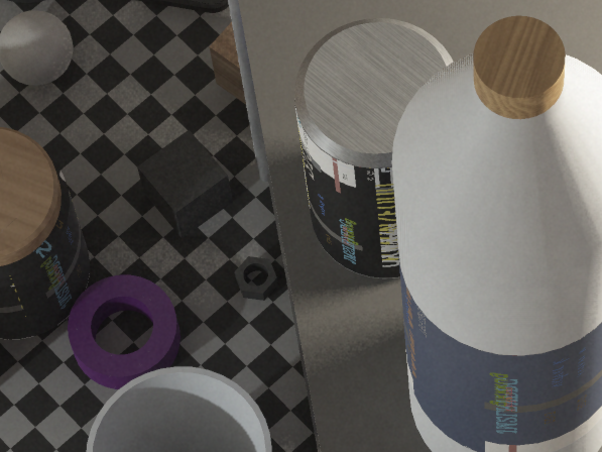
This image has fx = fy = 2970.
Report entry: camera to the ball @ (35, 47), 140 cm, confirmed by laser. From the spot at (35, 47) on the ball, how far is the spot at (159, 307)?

It comes to 14.1 cm.

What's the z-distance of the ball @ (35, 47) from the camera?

140 cm from the camera.

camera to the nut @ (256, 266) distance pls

The camera is 138 cm from the nut @ (256, 266).

